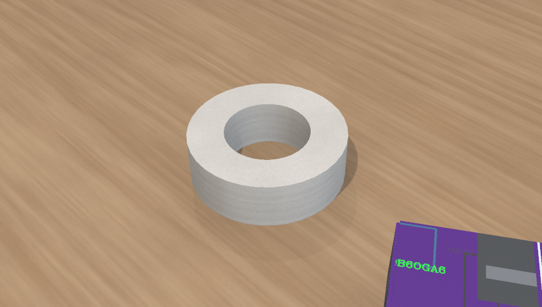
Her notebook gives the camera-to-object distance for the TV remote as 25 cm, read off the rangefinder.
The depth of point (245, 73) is 30.2 cm.
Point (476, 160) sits 25.5 cm from the camera.
